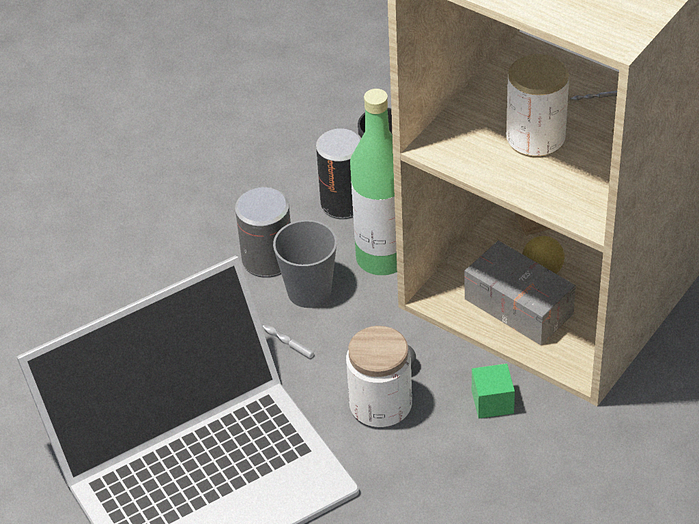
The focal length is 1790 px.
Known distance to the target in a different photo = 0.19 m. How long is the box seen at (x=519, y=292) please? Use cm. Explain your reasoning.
Distance from the camera ≈ 241.7 cm
Edge pixels: (473, 263), (566, 320)
Span in the image = √((566 − 473)² + (320 − 263)²) = 109 px
Physical span = distance from the camera × span in the image ÷ focal length = 241.7 × 109 ÷ 1790 = 14.7 cm
